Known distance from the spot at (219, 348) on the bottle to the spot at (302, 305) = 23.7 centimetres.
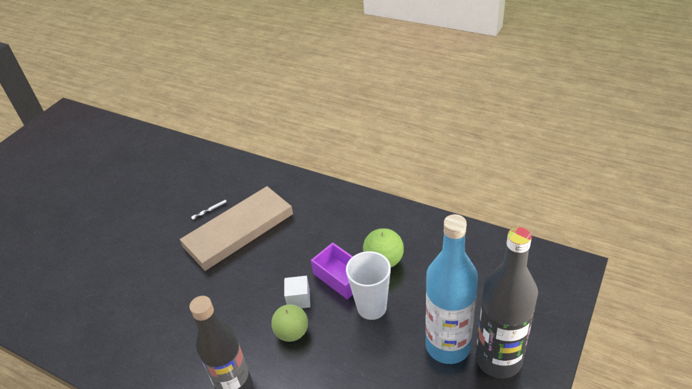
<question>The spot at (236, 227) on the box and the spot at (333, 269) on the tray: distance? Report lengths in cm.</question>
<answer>21.9</answer>
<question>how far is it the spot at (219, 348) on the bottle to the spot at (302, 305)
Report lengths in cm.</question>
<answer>23.7</answer>
